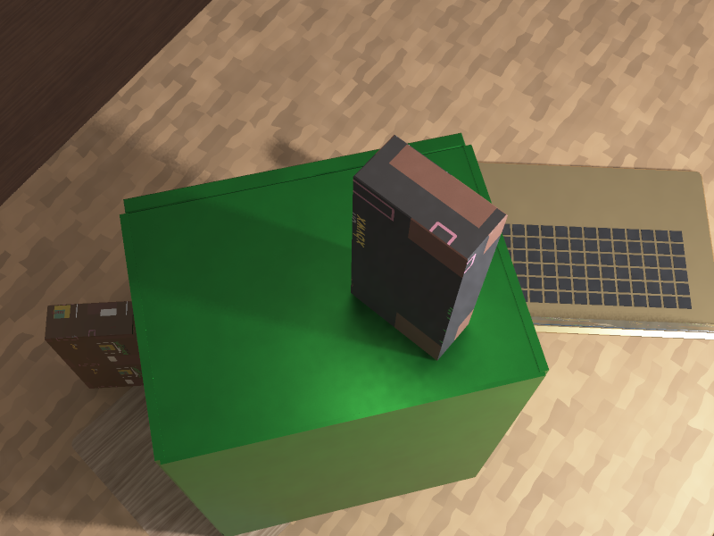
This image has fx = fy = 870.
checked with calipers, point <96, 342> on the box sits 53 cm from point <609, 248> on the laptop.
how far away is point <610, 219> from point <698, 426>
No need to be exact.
Approx. 23 cm
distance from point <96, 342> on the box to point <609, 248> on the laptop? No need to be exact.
53 cm
